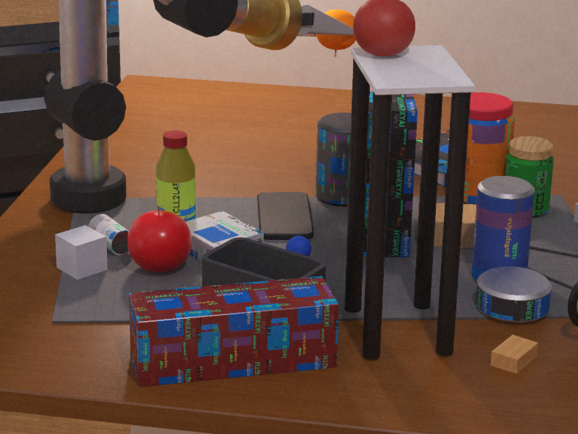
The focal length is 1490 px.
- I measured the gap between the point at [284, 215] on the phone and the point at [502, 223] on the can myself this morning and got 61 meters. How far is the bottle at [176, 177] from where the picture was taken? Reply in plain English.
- It's 1.84 meters away.
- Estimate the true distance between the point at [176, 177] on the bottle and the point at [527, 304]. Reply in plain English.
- It comes to 0.46 meters.
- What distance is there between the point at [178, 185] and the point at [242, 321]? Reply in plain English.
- Approximately 0.35 meters.
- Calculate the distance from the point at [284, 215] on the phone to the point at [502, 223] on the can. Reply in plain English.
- Roughly 0.33 meters. The 61 meters figure must have the wrong number or unit.
